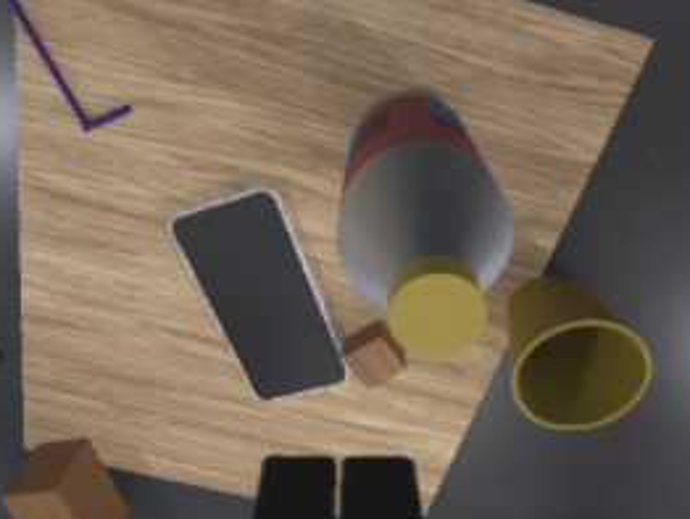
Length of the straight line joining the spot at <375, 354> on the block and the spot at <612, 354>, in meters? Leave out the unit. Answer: 0.147
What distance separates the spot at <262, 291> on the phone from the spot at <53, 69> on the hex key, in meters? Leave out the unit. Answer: 0.175
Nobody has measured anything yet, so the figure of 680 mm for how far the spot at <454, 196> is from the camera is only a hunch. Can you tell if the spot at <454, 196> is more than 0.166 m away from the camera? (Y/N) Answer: Y
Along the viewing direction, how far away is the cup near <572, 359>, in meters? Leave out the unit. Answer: 0.375
